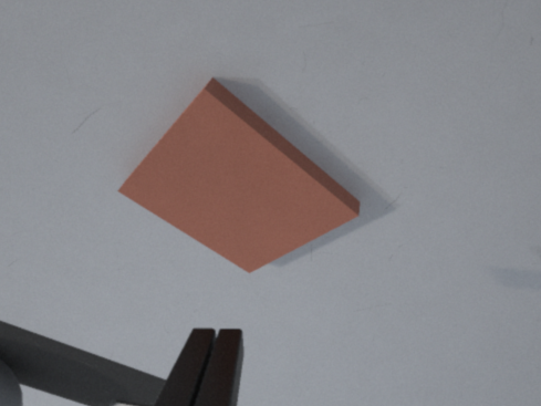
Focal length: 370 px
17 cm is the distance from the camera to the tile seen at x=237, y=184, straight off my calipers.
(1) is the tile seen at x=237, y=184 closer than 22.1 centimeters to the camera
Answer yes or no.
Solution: yes
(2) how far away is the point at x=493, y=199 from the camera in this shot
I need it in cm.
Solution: 15.3
